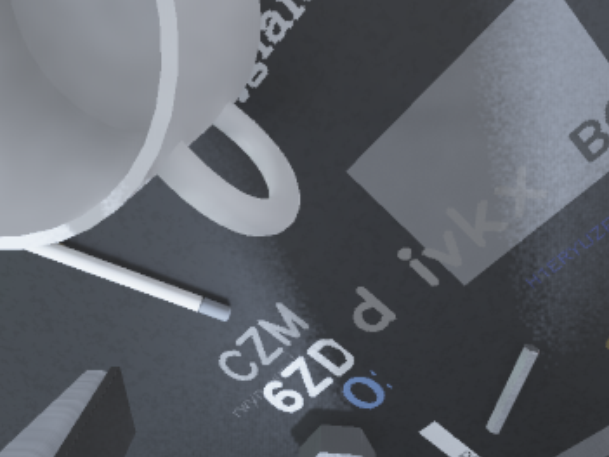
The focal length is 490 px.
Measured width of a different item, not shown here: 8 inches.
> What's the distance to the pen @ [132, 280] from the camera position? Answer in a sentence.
Seen from the camera, the pen @ [132, 280] lies at a depth of 8.9 inches.
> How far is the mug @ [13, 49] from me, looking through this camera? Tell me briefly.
The depth of the mug @ [13, 49] is 7.3 inches.
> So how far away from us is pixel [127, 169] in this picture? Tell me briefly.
Pixel [127, 169] has a depth from the camera of 5.9 inches.
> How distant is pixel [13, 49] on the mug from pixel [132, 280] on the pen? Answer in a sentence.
The segment joining pixel [132, 280] on the pen and pixel [13, 49] on the mug has a length of 3.9 inches.
